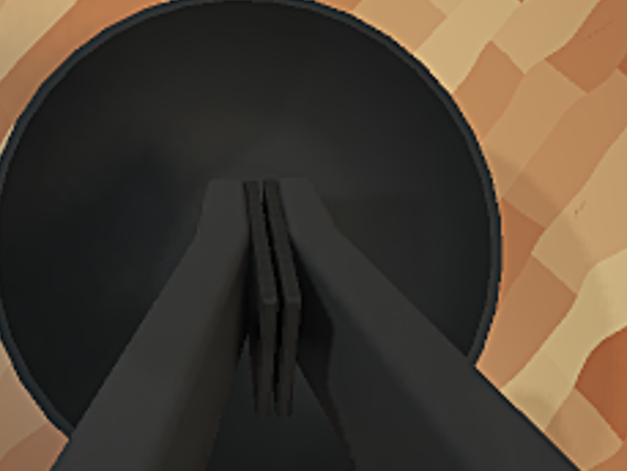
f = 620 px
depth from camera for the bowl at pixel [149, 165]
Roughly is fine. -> Approx. 20 cm
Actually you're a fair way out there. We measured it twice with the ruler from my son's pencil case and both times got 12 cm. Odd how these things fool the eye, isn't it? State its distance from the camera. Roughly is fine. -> 12 cm
